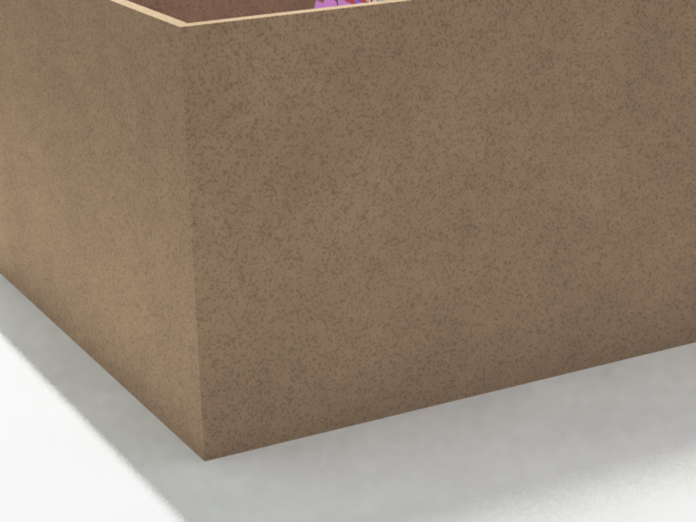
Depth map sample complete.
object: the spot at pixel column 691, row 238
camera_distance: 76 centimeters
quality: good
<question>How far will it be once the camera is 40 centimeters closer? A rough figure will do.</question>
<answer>36 centimeters</answer>
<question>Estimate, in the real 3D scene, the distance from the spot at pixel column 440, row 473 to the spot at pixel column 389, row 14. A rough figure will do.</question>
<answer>18 centimeters</answer>
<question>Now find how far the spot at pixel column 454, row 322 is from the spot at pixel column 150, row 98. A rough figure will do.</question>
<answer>16 centimeters</answer>
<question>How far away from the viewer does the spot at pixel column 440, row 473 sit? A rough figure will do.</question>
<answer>65 centimeters</answer>
